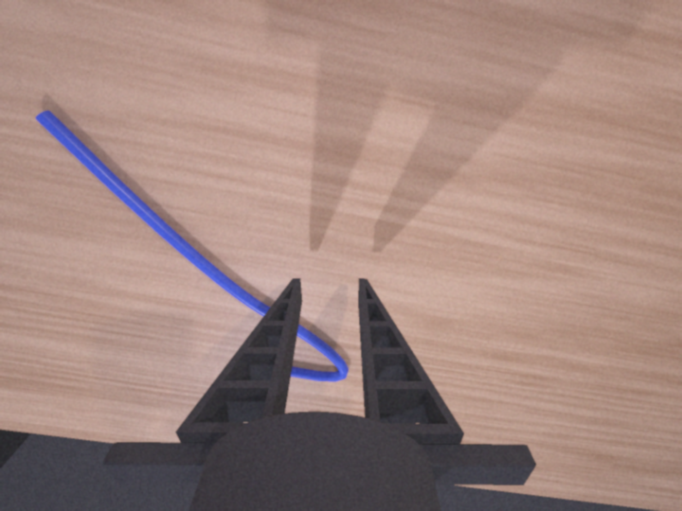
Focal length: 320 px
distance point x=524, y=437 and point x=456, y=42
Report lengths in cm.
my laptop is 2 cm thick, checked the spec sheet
27.5
